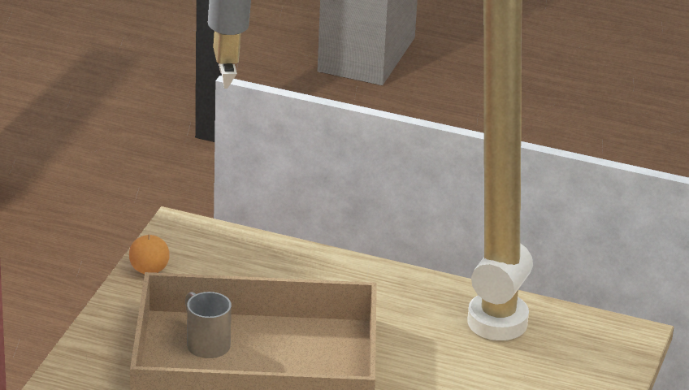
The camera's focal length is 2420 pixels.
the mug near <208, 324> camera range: 3.9 m.
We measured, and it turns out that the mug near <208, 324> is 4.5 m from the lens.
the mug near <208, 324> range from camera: 4.5 m.
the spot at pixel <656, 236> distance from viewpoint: 5 m.
